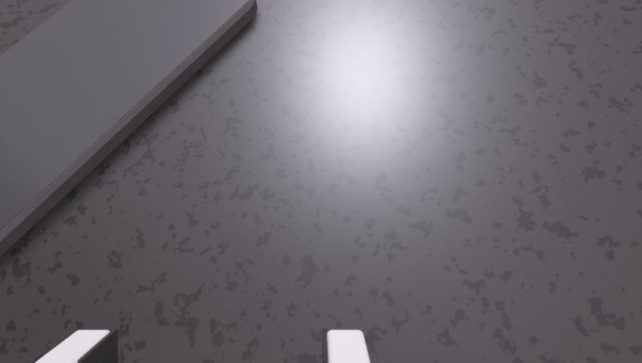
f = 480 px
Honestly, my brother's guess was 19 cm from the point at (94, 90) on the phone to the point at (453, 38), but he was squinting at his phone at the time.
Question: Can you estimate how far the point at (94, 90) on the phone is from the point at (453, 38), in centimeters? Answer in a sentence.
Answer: The point at (94, 90) on the phone and the point at (453, 38) are 13.7 cm apart.

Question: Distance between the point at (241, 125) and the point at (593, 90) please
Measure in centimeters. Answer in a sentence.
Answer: The straight-line distance between the point at (241, 125) and the point at (593, 90) is 12.5 cm.

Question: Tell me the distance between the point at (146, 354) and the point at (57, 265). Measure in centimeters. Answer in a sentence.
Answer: From the point at (146, 354) to the point at (57, 265) it is 4.4 cm.

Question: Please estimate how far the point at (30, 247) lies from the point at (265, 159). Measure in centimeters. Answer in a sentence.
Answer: Measured point to point, the point at (30, 247) and the point at (265, 159) are 8.2 cm apart.

